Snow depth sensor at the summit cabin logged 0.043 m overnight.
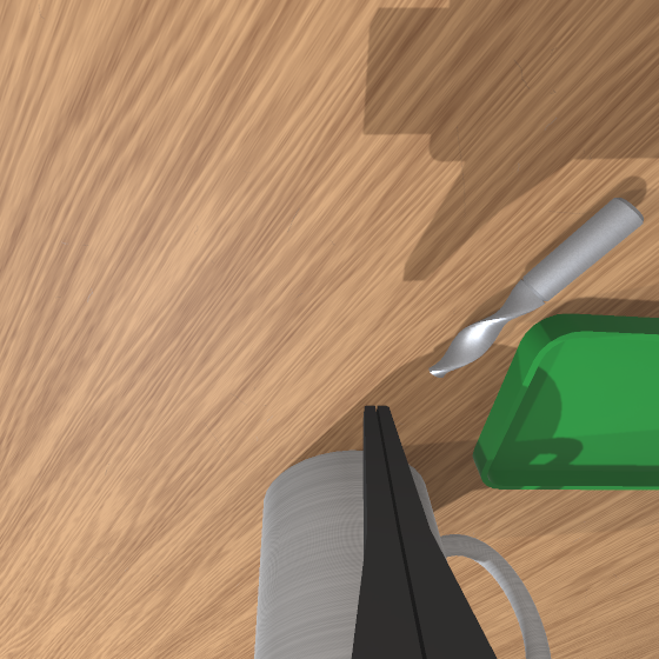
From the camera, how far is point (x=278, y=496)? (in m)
Close to 0.214 m.
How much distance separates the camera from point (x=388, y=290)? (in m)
The depth is 0.165 m.
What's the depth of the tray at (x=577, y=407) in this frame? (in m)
Around 0.205 m.
